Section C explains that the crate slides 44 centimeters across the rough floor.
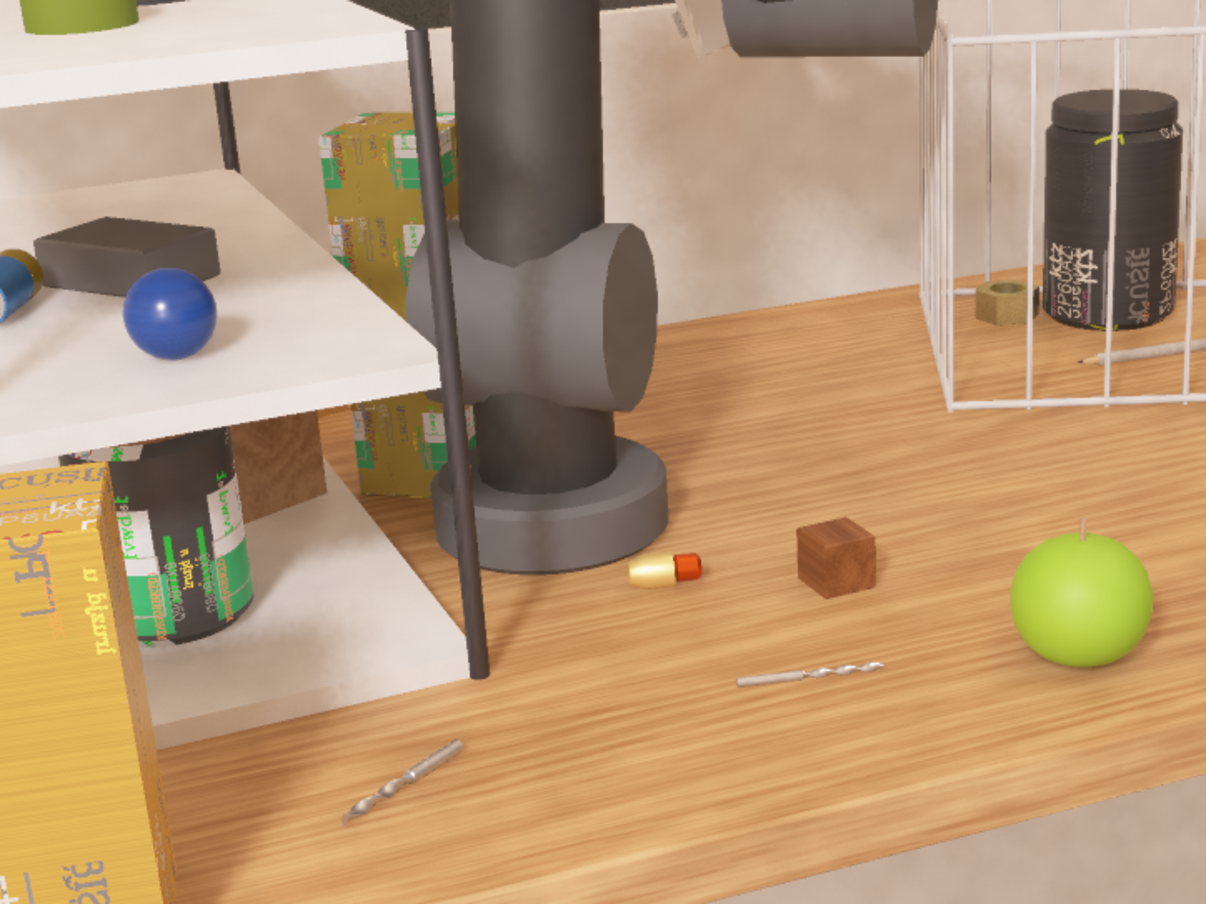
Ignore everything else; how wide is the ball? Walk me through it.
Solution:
Distance: about 84.3 cm
Edges: (124, 313), (217, 313)
Size in pixels = 217 - 124 = 93 px
Focal length: about 1970 px
True size = distance * size in pixels / focal length = 84.3 * 93 / 1970 = 4.0 cm
